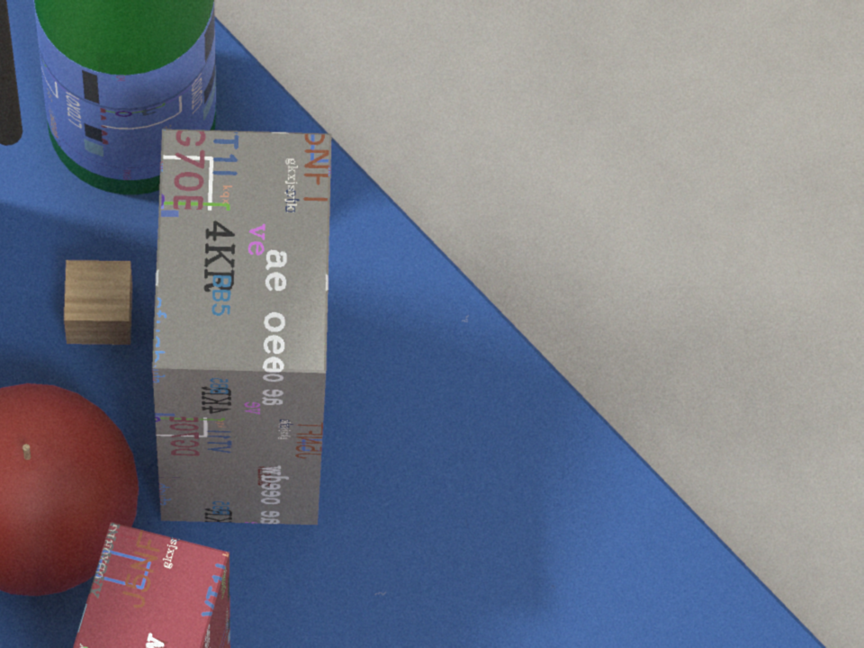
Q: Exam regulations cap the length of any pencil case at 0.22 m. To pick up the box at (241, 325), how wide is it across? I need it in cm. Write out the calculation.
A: Depth ≈ 139.1 cm
Edge pixels: (154, 324), (326, 329)
Apparent size = √((326 − 154)² + (329 − 324)²) = 172 px
Focal length ≈ 3980 px
True size = depth × apparent size / focal length = 139.1 × 172 / 3980 = 6.0 cm
